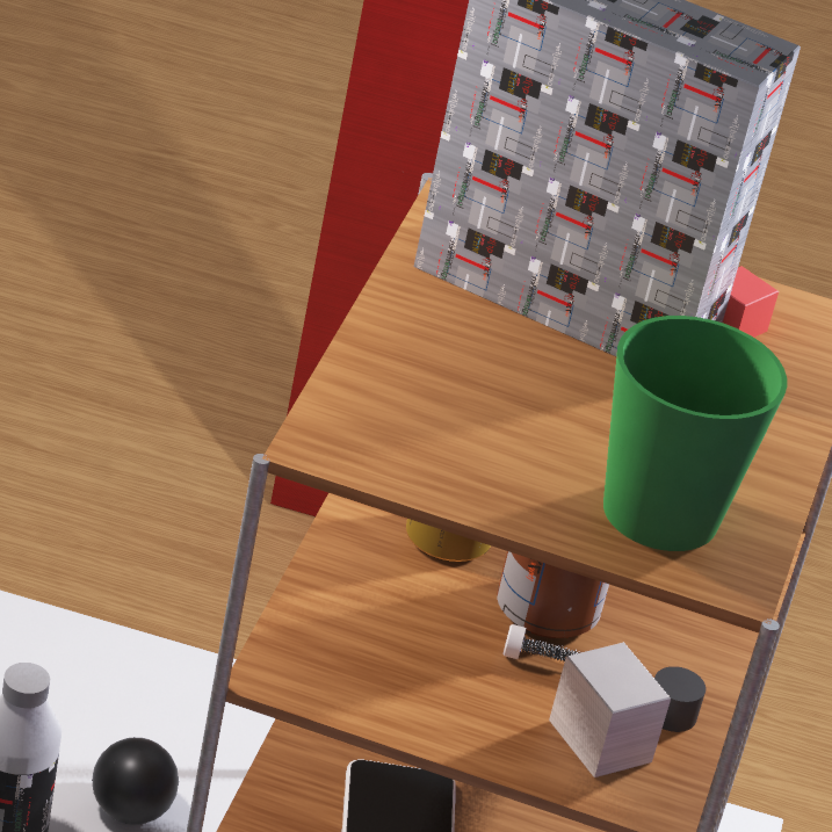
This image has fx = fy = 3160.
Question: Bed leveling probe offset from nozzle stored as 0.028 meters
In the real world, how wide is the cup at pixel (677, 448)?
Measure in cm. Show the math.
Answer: Depth ≈ 162.8 cm
Endpoints: (611, 427), (760, 441)
Size in the image = sqrt((760 - 611)^2 + (441 - 427)^2) = 150 px
Physical size = depth * size in the image / focal length = 162.8 * 150 / 3160 = 7.7 cm
